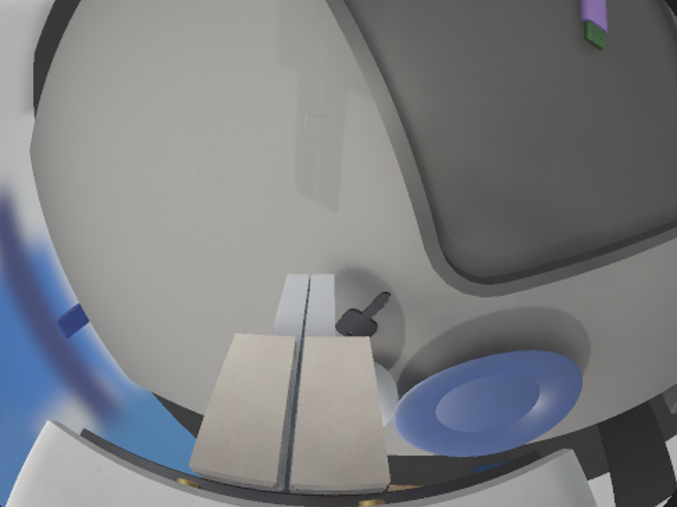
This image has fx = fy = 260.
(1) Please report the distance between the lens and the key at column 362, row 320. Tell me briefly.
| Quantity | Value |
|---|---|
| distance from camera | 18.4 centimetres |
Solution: The depth is 18.4 centimetres.
